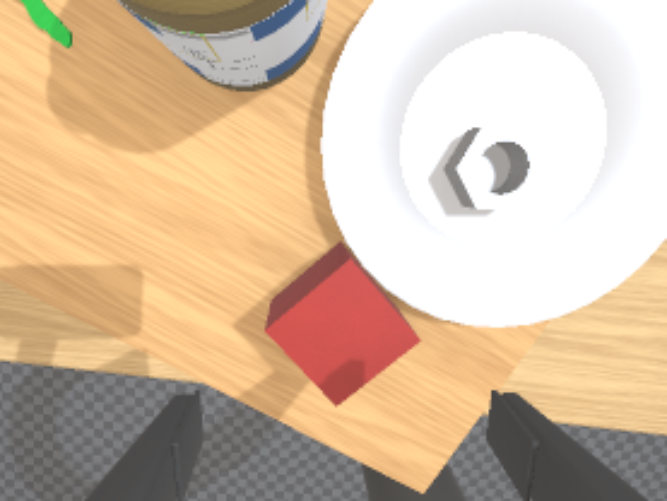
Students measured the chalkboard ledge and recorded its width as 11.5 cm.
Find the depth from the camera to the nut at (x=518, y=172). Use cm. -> 19.7
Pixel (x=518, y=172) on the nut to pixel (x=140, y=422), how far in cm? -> 106.4
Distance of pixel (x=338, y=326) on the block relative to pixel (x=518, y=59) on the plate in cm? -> 13.2
